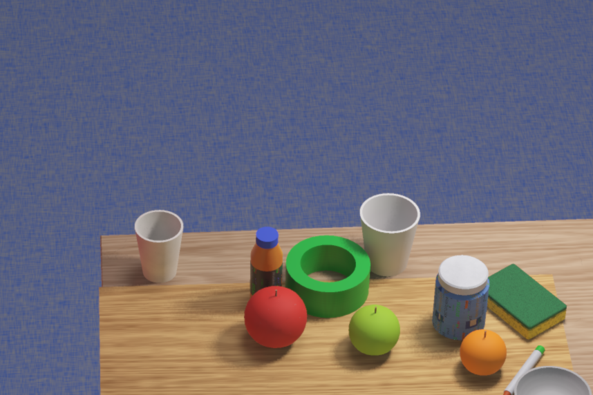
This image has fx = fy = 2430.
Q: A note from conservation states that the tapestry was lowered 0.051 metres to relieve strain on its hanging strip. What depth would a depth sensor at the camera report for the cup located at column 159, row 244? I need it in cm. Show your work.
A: Real span: about 5.6 cm
Edge pixels: (138, 246), (180, 246)
Span in pixels = 180 - 138 = 42 px
Depth = focal length * real span / span in pixels = 2430 * 5.6 / 42 = 324.0 cm
